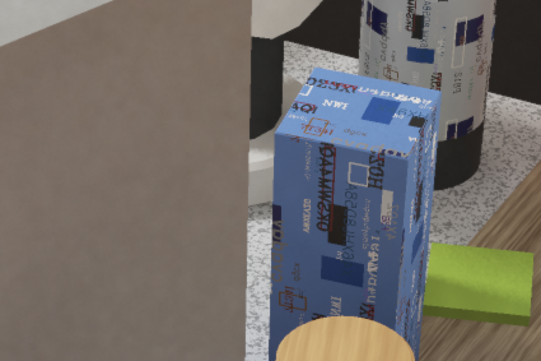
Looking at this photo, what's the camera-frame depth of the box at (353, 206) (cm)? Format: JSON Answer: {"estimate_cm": 98}
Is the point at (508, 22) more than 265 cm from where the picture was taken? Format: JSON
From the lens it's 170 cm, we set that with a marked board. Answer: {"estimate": false}
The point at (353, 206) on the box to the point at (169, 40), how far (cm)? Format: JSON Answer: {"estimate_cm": 49}
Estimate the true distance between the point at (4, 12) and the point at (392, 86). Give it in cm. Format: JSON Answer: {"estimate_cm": 56}
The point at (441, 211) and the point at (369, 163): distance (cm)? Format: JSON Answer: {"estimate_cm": 31}
